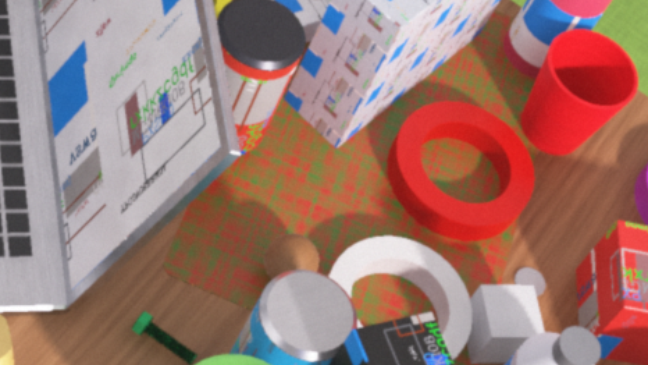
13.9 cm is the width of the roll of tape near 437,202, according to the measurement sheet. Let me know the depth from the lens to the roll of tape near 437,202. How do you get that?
Actual size ≈ 13.9 cm, as given
Opposite edges: (397, 133), (521, 208)
Apparent size = sqrt((521 - 397)^2 + (208 - 133)^2) = 145 px
Focal length ≈ 1660 px
Depth = focal length * actual size / apparent size = 1660 * 13.9 / 145 = 159.1 cm
